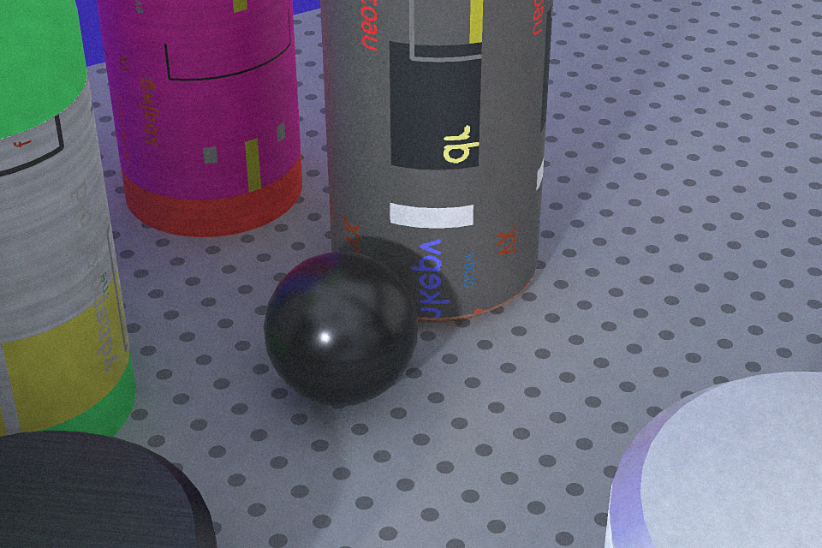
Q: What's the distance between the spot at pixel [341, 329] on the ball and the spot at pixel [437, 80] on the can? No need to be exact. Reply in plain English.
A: Approximately 0.07 meters.
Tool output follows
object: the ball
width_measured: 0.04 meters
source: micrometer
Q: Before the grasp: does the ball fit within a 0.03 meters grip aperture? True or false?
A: False
